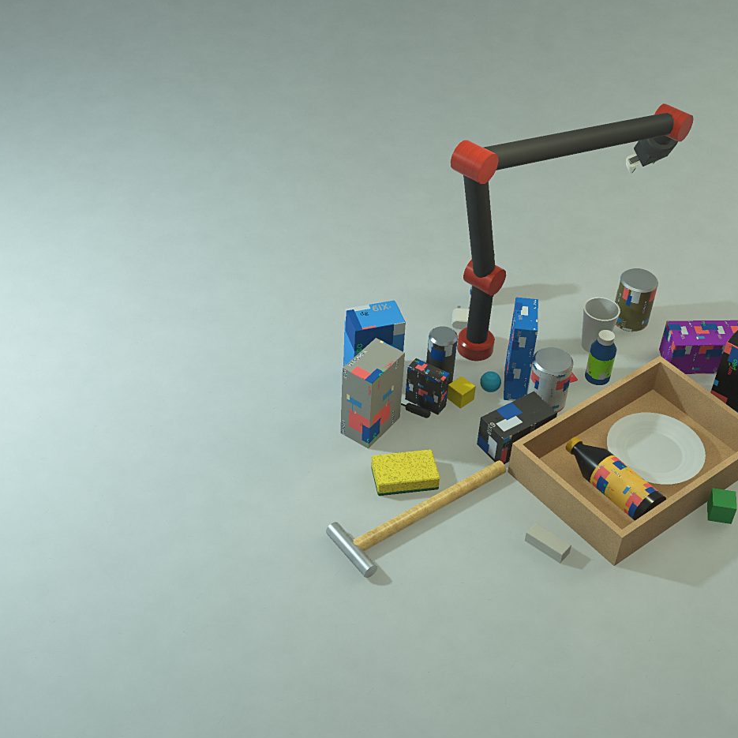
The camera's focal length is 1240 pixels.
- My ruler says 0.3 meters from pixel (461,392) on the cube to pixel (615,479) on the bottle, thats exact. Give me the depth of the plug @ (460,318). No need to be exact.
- 2.2 meters
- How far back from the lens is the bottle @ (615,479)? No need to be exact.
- 1.9 meters
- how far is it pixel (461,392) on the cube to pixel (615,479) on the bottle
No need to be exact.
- 0.3 meters
